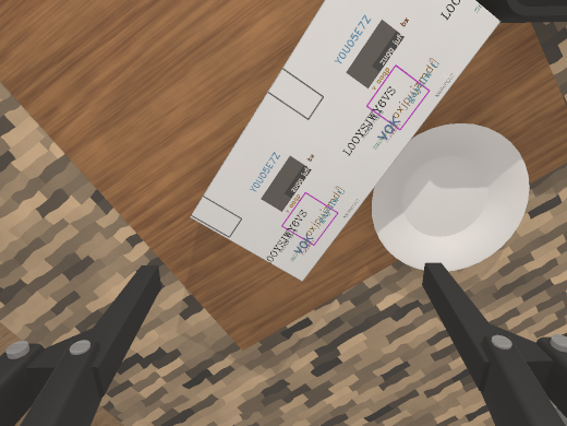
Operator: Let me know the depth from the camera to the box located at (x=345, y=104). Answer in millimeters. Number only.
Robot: 296
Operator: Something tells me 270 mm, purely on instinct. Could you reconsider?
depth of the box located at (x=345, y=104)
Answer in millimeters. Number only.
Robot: 296
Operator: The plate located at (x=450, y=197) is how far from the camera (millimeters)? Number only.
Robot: 388
